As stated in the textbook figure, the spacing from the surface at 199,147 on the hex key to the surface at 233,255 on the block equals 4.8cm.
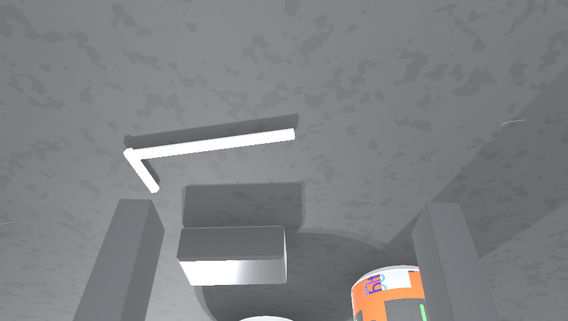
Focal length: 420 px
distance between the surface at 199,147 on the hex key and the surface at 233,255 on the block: 4.8cm
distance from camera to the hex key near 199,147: 12.1cm
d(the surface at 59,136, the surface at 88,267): 8.7cm
